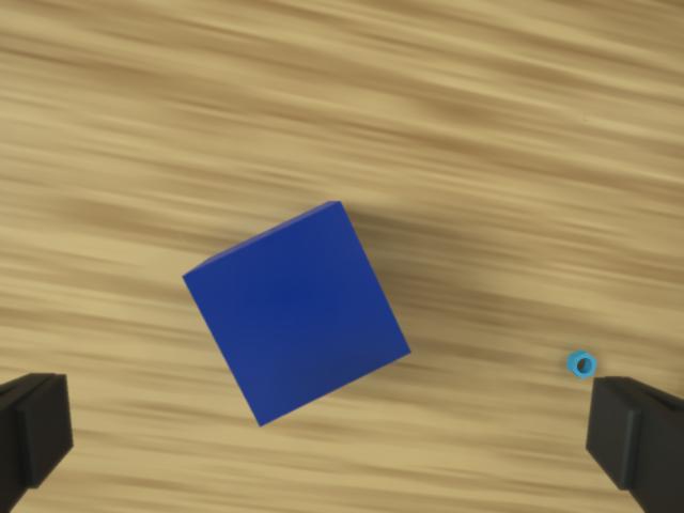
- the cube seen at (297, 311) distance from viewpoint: 16 centimetres.
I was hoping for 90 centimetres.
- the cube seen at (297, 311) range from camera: 16 centimetres.
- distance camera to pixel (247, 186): 20 centimetres.
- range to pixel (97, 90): 20 centimetres.
